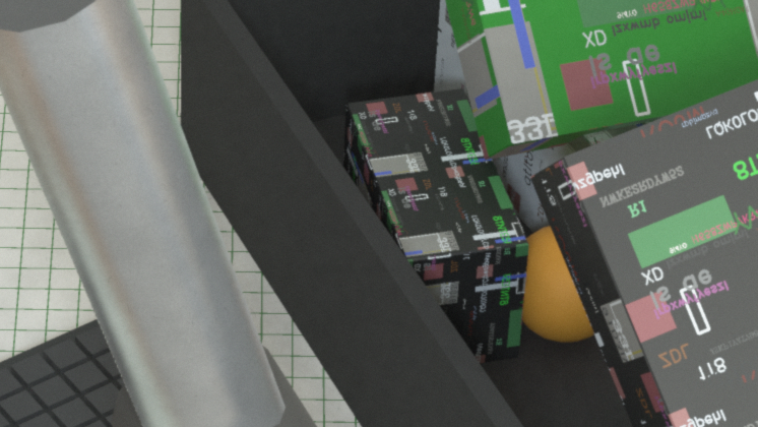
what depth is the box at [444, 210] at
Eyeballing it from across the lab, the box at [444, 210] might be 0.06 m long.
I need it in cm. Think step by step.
Real size ~ 14.7 cm
Edge pixels: (390, 97), (500, 359)
Size in pixels = sqrt((500 - 390)**2 + (359 - 97)**2) = 284 px
Focal length ~ 3440 px
Depth = focal length * real size / size in pixels = 3440 * 14.7 / 284 = 178.1 cm
